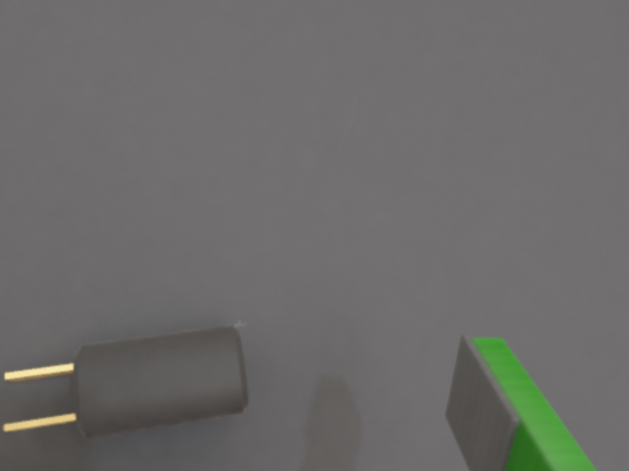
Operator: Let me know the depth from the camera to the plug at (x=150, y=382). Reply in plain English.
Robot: I'd estimate 127 mm.
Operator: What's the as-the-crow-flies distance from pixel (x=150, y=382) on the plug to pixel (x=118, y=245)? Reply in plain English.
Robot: Straight line: 51 mm.
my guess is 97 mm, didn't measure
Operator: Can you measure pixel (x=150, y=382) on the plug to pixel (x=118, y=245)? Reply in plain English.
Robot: roughly 51 mm
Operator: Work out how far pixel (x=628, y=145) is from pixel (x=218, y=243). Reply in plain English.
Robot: Roughly 168 mm in a straight line.
